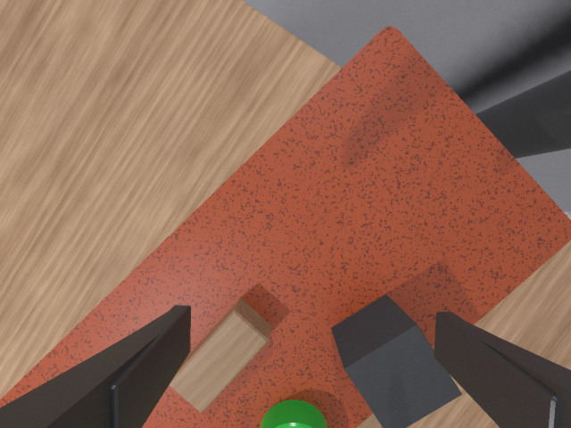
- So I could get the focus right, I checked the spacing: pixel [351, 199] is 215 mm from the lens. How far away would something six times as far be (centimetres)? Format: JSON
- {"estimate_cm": 129}
